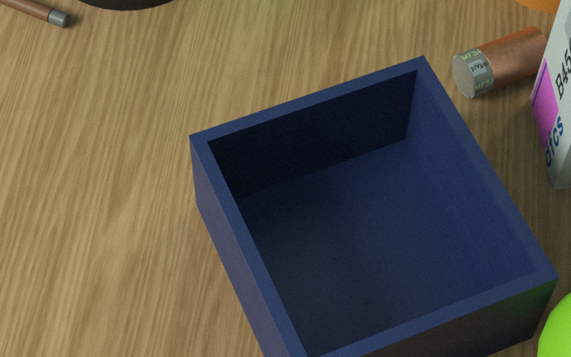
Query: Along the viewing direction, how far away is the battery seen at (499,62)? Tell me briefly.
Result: Somewhere near 65.1 centimetres.
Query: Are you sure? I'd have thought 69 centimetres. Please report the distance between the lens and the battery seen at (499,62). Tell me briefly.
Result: I'd say 65.1 centimetres.
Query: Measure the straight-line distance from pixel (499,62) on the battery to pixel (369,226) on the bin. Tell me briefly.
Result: Approximately 12.1 centimetres.
